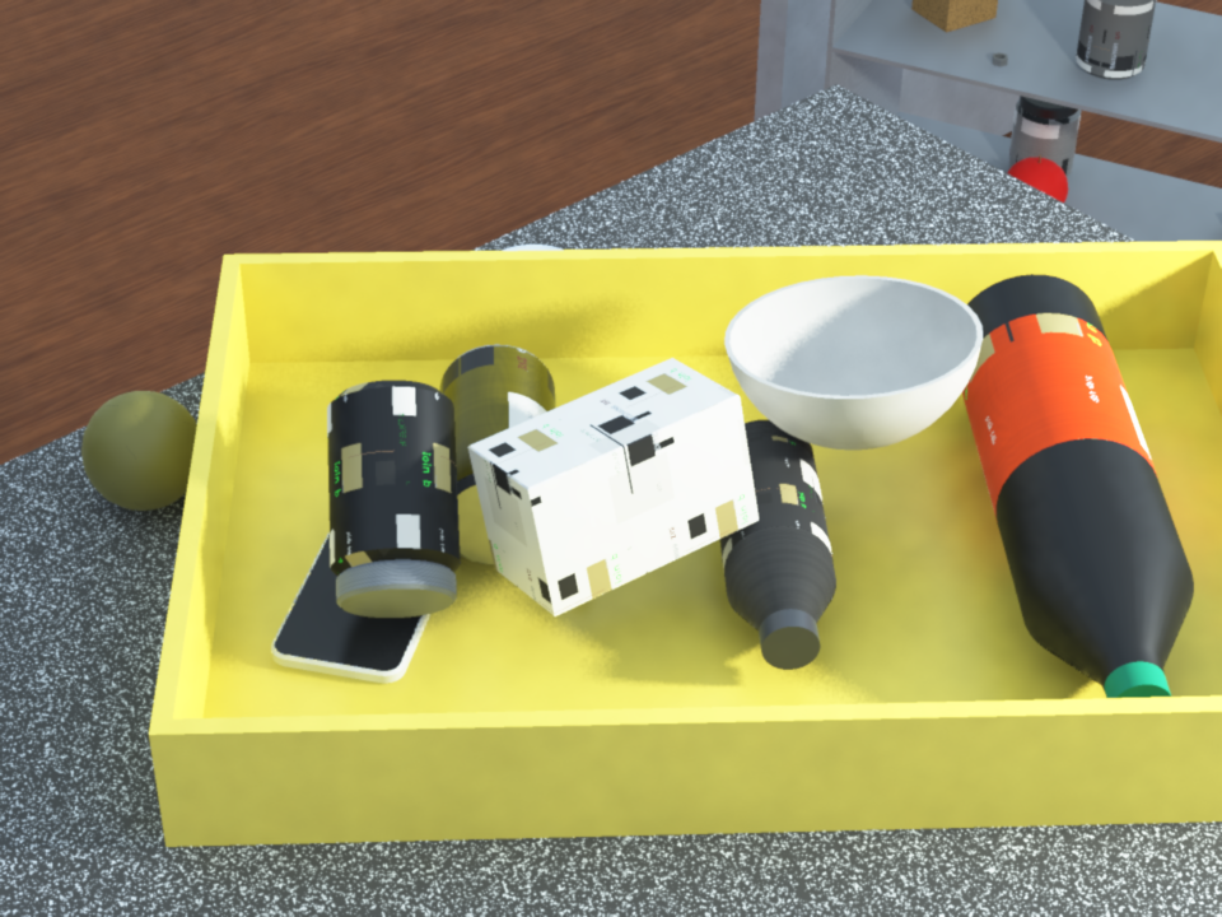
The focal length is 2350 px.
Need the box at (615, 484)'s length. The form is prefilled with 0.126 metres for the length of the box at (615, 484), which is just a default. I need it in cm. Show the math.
Depth ≈ 120.3 cm
Endpoints: (489, 540), (743, 430)
Apparent size = sqrt((743 - 489)^2 + (540 - 430)^2) = 277 px
True size = depth * apparent size / focal length = 120.3 * 277 / 2350 = 14.2 cm
